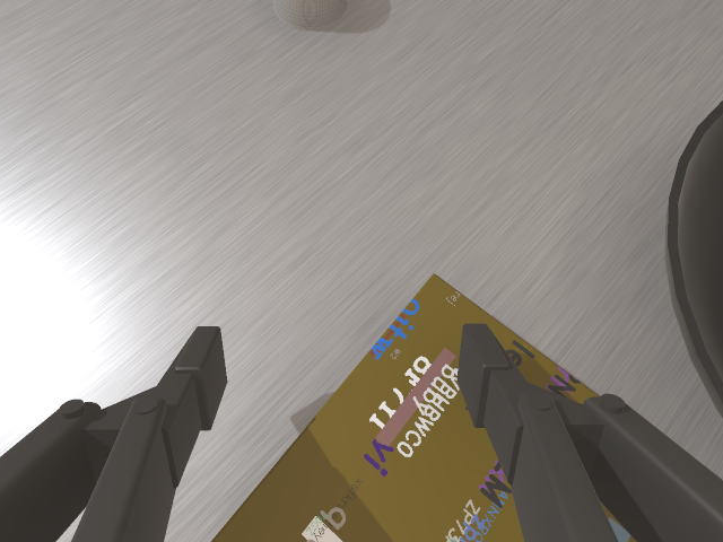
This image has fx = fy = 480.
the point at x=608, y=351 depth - 0.173 metres.
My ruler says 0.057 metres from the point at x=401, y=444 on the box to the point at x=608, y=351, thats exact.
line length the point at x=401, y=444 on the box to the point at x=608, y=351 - 0.057 metres.
